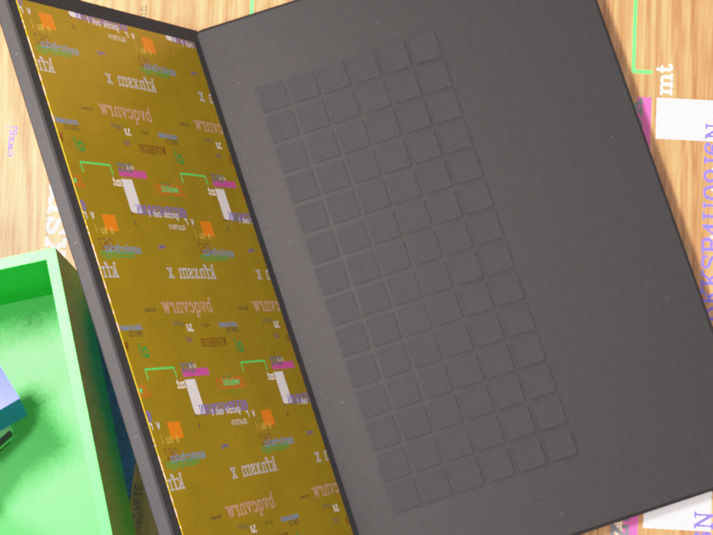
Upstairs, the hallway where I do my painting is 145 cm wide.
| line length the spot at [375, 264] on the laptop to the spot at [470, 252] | 6 cm |
